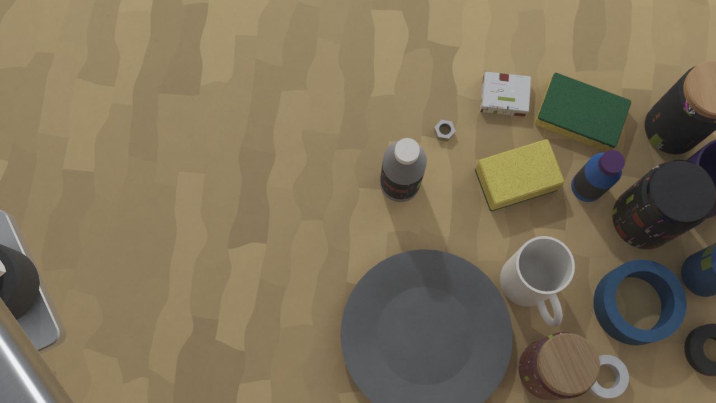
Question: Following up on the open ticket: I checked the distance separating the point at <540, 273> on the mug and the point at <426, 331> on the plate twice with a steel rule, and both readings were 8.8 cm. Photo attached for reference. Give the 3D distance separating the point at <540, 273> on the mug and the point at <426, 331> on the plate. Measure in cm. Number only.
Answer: 8.8

